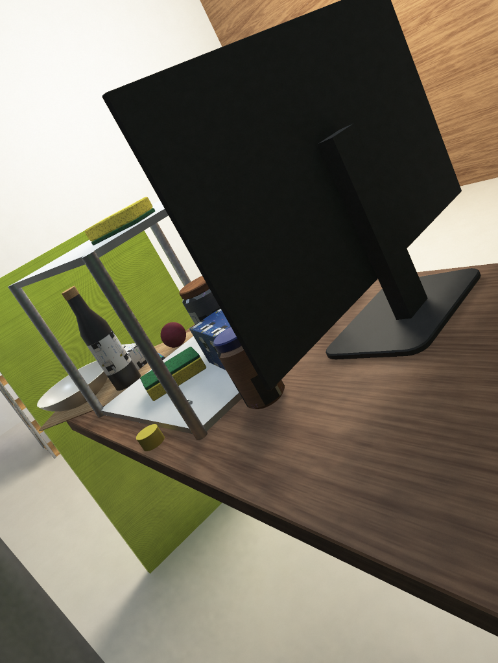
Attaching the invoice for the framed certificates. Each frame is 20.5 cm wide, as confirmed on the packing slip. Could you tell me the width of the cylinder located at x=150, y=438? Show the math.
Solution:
Depth ≈ 83.0 cm
Edge pixels: (140, 444), (160, 431)
Size in the image = √((160 − 140)² + (444 − 431)²) = 24 px
Focal length ≈ 550 px
Physical size = depth × size in the image ÷ focal length = 83.0 × 24 ÷ 550 = 3.6 cm
